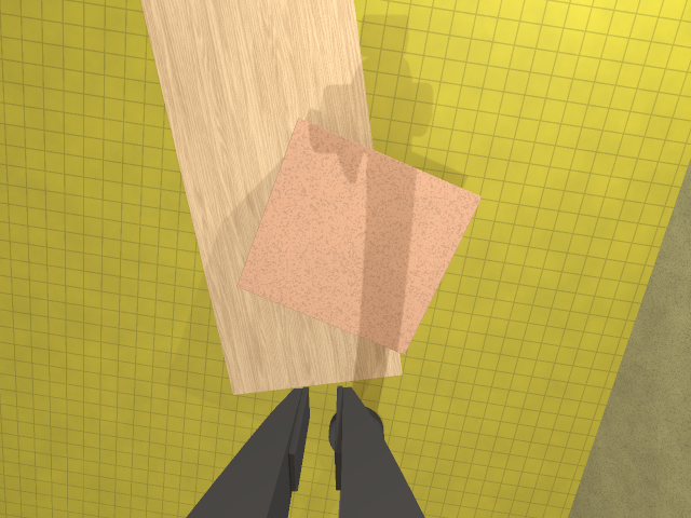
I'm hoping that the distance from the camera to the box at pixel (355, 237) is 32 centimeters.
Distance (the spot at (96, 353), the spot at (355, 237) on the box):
48 centimeters
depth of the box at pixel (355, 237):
42 centimeters
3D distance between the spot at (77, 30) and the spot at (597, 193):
75 centimeters
